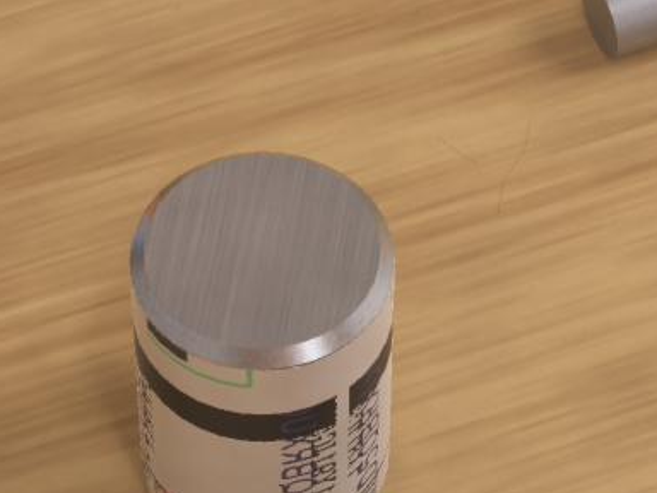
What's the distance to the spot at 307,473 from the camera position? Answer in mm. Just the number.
1180
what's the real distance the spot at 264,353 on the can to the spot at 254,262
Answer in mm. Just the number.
30
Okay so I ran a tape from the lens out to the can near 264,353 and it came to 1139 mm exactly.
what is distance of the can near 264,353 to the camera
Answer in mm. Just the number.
1139
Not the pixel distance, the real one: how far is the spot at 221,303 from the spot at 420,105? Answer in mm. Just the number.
198
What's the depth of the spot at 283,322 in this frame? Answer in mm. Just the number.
1144
